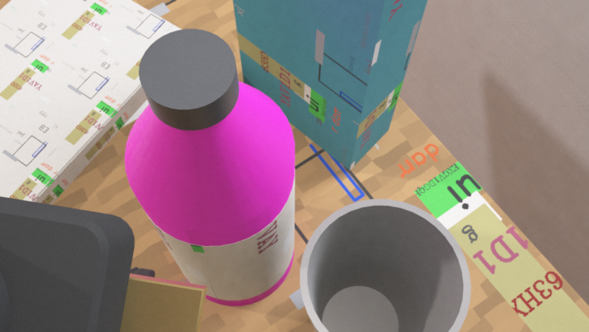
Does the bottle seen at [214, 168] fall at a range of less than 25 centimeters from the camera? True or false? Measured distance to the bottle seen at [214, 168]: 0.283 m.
False

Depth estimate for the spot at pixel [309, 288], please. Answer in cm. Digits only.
34.8

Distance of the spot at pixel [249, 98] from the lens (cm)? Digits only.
29.4

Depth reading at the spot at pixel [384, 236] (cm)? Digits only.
38.7

